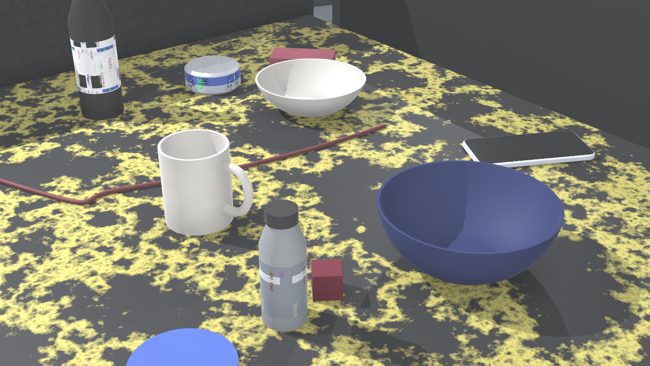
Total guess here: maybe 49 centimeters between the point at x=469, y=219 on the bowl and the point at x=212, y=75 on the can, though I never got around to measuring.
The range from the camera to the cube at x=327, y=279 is 80 centimeters.
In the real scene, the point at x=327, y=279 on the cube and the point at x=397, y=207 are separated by 14 centimeters, point to point.
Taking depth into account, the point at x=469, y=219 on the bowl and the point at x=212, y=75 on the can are 51 centimeters apart.
